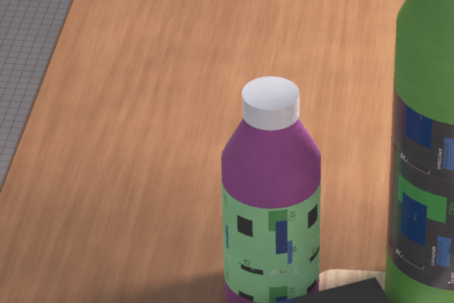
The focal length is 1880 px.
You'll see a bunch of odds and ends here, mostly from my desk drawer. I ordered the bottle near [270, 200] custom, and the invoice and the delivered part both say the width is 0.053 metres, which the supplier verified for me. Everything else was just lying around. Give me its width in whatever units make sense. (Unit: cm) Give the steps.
Actual size = 5.3 cm, as given
So the width is 5.3 cm.
